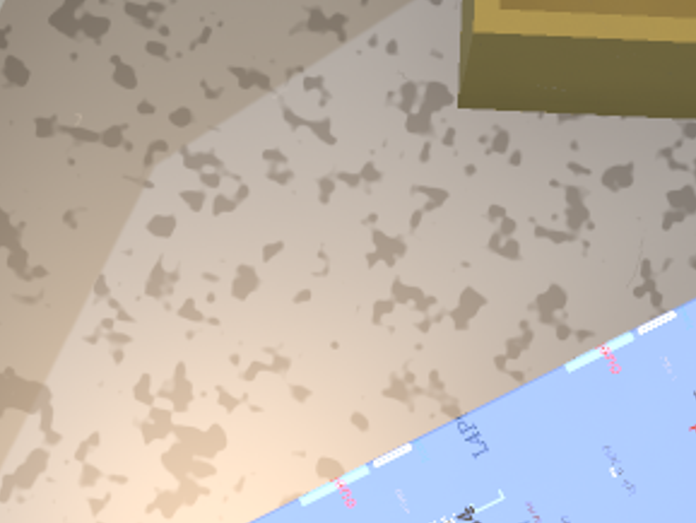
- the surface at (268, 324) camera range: 1.5 m
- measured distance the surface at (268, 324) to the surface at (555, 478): 0.1 m
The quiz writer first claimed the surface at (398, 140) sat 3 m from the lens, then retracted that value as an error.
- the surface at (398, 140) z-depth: 1.6 m
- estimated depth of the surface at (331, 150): 1.6 m
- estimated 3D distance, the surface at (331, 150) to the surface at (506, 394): 0.1 m
